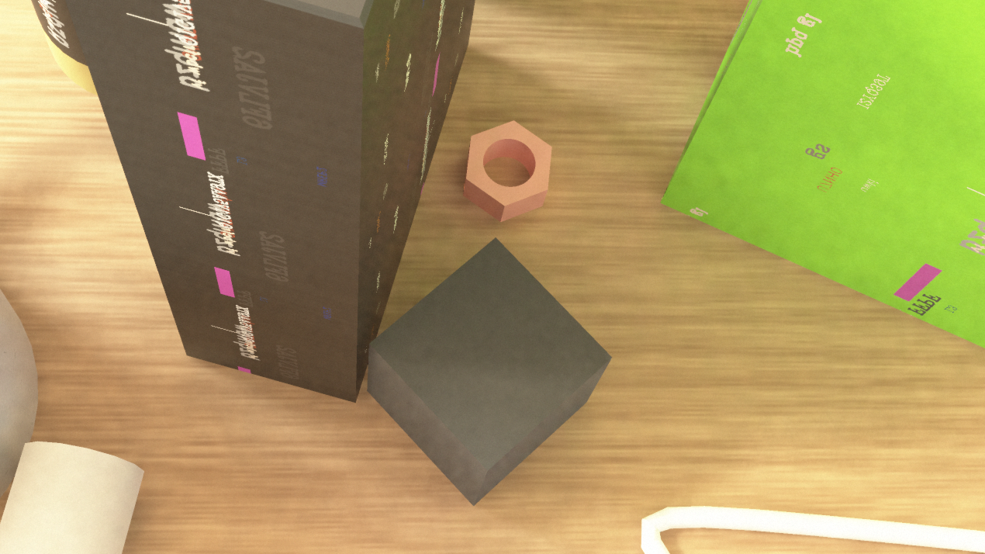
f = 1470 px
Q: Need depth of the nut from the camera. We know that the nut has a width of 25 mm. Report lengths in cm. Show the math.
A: True size ≈ 2.5 cm (from the question)
Edges: (466, 166), (548, 176)
Apparent size = √((548 − 466)² + (176 − 166)²) = 83 px
Depth = focal length × true size / apparent size = 1470 × 2.5 / 83 = 44.3 cm
